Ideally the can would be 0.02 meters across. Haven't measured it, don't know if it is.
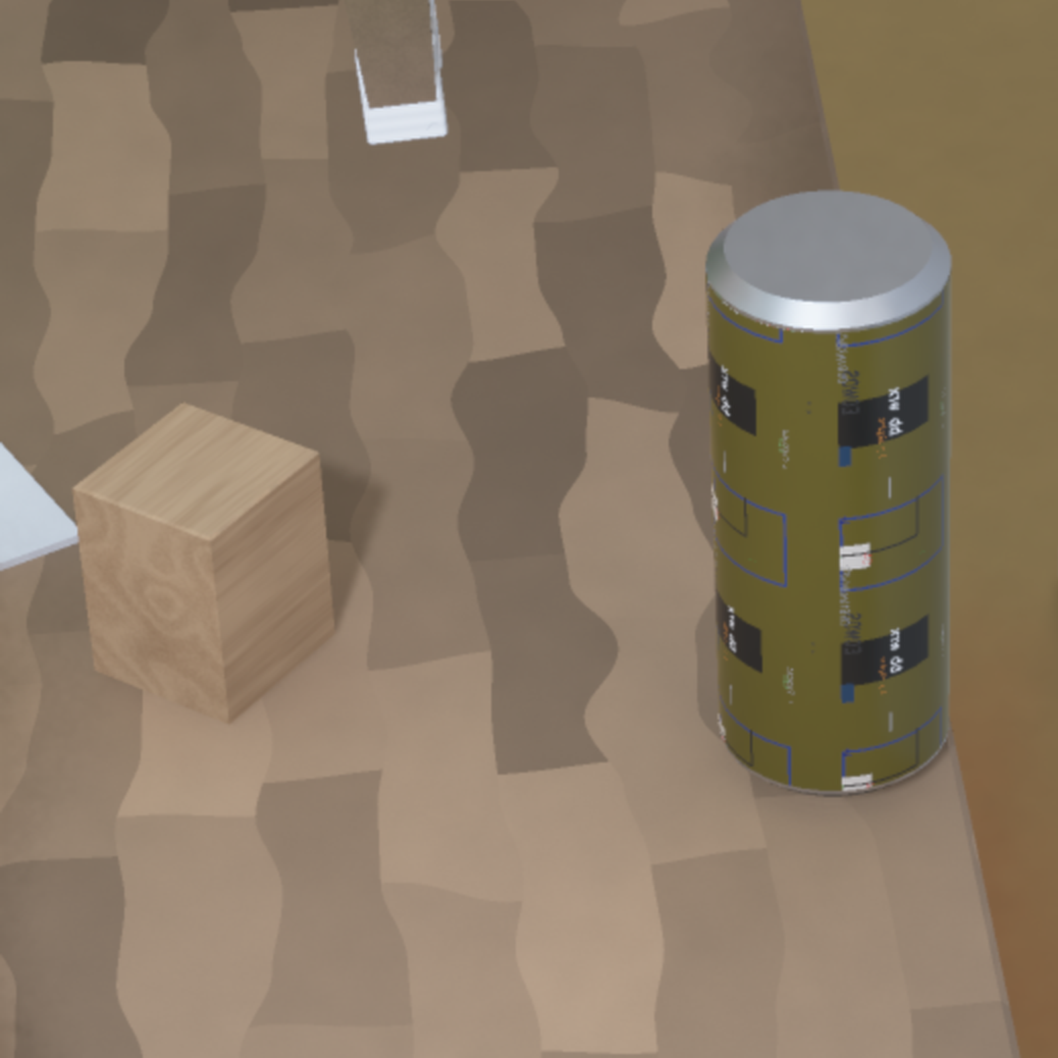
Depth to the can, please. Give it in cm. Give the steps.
Real size ≈ 5.2 cm
Edge pixels: (712, 494), (948, 494)
Size in the image = 948 − 712 = 236 px
Focal length ≈ 4790 px
Depth = focal length × real size ÷ size in the image = 4790 × 5.2 ÷ 236 = 105.5 cm
